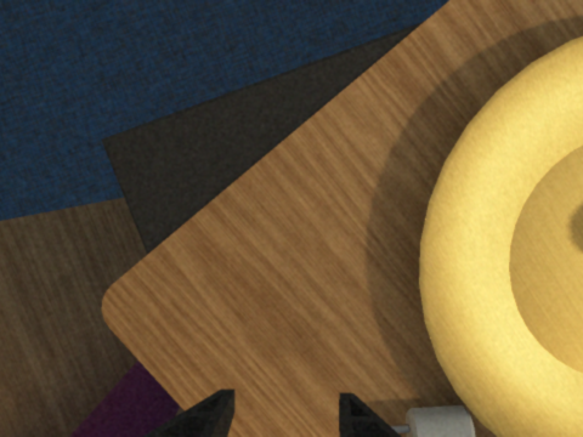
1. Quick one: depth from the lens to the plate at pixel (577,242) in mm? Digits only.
249
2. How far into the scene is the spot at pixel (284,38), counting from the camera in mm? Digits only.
1023
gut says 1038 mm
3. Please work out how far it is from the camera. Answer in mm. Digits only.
1023
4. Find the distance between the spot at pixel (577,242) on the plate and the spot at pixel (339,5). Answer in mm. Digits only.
883
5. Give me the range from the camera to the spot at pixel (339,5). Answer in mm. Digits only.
1009
